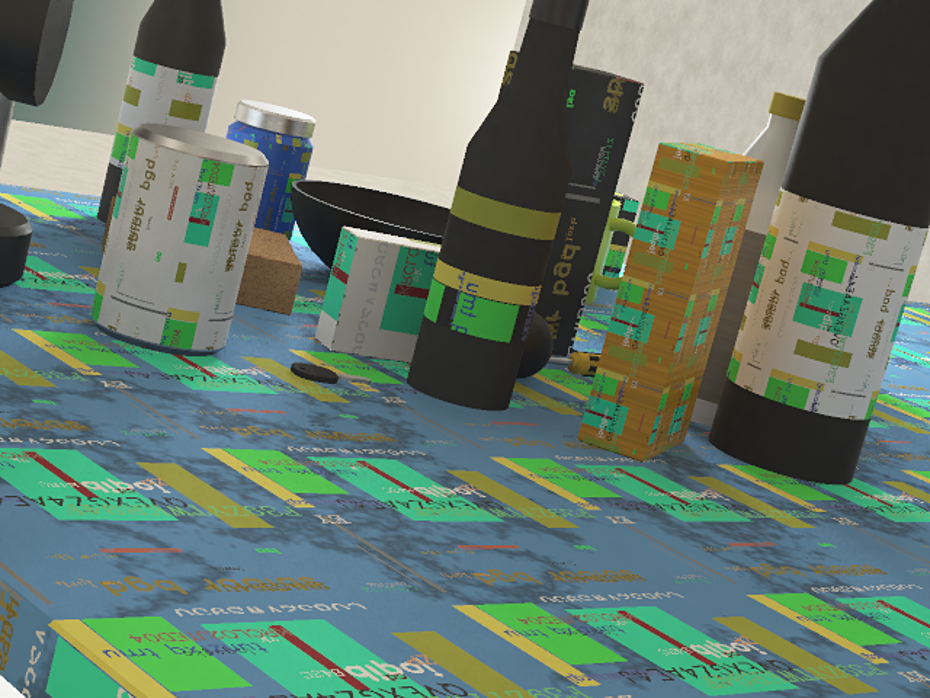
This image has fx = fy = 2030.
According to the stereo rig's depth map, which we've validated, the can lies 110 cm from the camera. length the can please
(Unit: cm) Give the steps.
Depth = 110.0 cm (from the question)
Edge pixels: (151, 350), (203, 132)
Apparent size = sqrt((203 - 151)^2 + (350 - 132)^2) = 224 px
True size = depth * apparent size / focal length = 110.0 * 224 / 2030 = 12.1 cm
